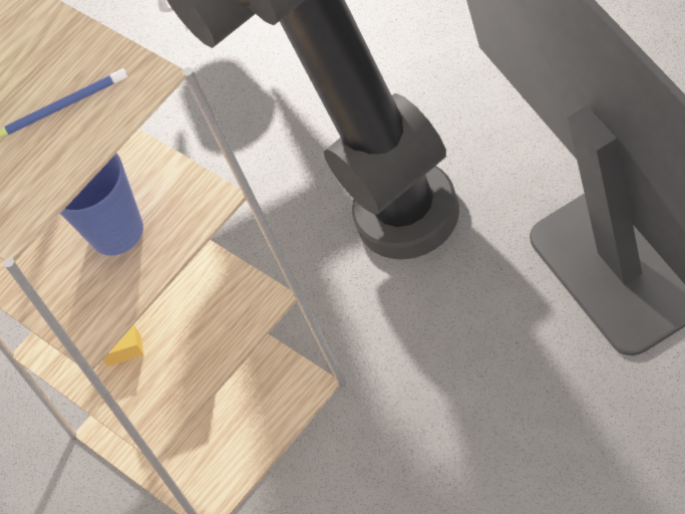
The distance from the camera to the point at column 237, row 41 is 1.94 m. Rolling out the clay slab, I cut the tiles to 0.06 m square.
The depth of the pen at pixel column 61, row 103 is 1.29 m.
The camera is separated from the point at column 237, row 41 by 1.94 m.
